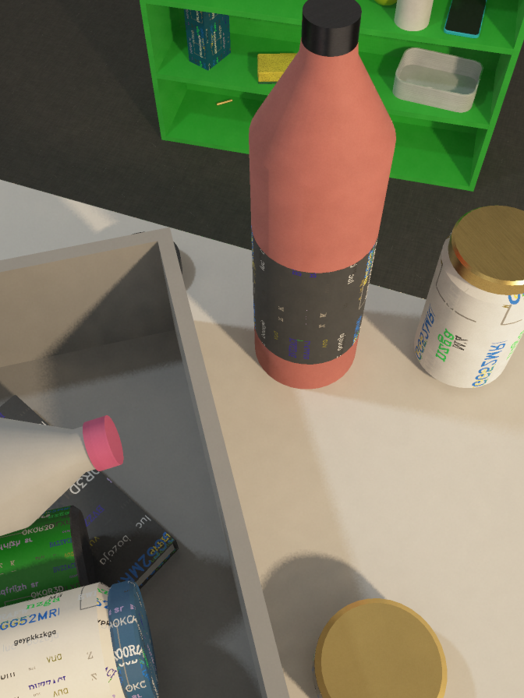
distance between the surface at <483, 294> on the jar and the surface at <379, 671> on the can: 260 millimetres
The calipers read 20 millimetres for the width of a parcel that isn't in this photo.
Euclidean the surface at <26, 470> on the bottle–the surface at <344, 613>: 228 millimetres
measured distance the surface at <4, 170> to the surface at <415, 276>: 1102 millimetres
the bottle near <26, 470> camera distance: 396 millimetres
